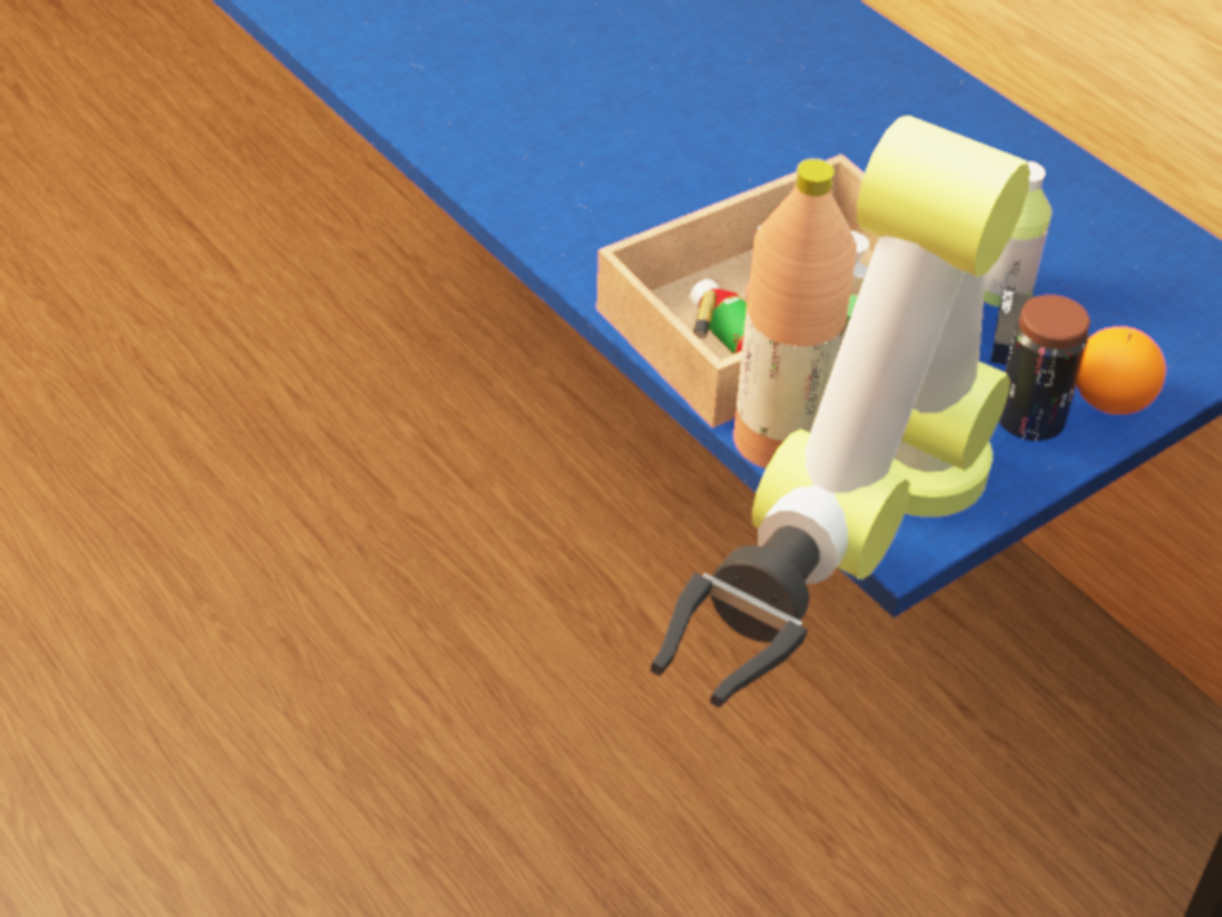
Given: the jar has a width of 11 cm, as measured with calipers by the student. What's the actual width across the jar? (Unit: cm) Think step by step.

Real size = 11.0 cm (your figure)
No estimate is needed, so the answer is 11.0 cm.
